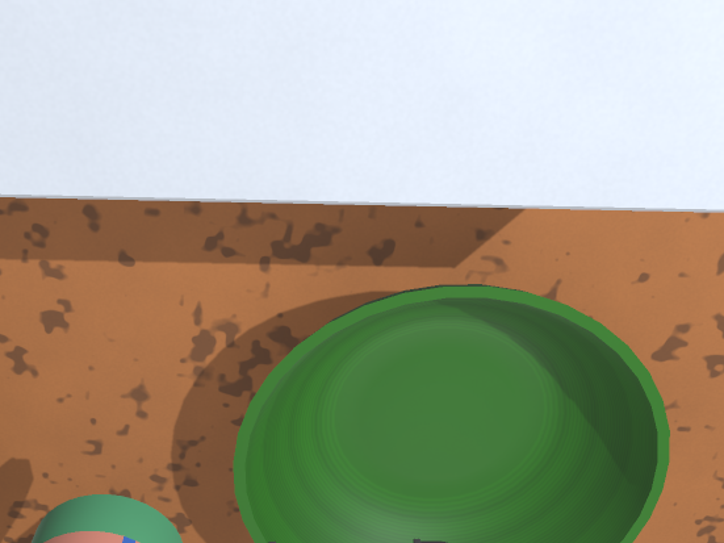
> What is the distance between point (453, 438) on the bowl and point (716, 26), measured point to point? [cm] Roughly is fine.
15 centimeters
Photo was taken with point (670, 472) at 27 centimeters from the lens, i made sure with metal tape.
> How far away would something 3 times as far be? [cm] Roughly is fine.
81 centimeters
